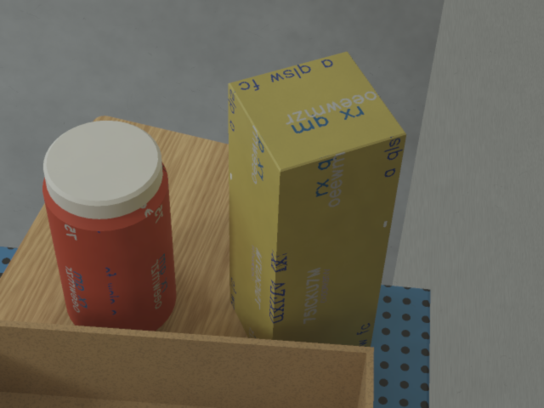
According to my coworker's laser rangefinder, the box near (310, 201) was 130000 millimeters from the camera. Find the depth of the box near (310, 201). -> I think there's been a mix-up: it looks like 549 millimeters, not 130000 millimeters.
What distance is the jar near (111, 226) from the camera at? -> 595 millimeters
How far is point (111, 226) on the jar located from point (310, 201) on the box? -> 120 millimeters
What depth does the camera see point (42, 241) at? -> 739 millimeters
